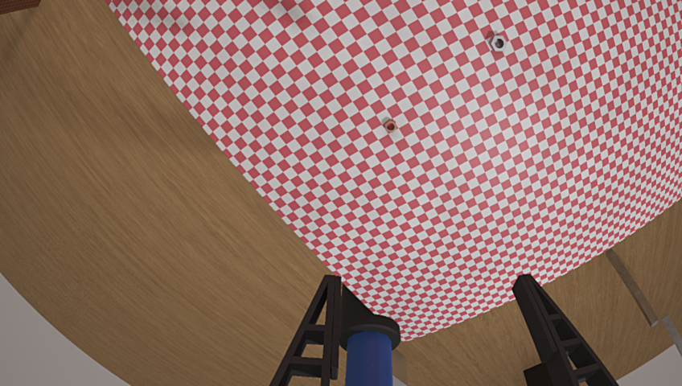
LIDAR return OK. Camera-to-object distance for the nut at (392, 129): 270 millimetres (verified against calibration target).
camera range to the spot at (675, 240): 1215 millimetres
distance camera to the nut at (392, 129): 270 millimetres
